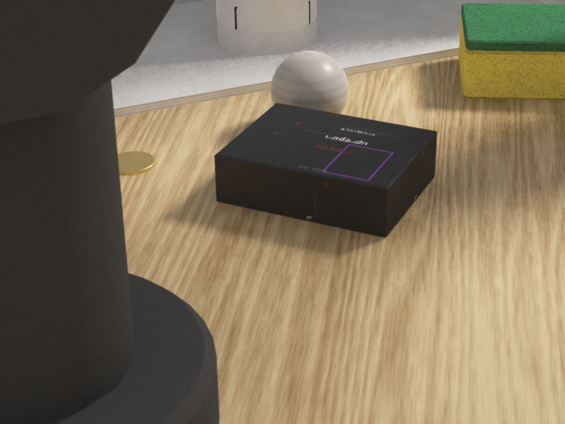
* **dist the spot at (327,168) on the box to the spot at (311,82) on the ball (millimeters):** 89
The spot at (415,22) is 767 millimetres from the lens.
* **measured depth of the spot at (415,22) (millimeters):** 767
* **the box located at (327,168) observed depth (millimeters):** 546
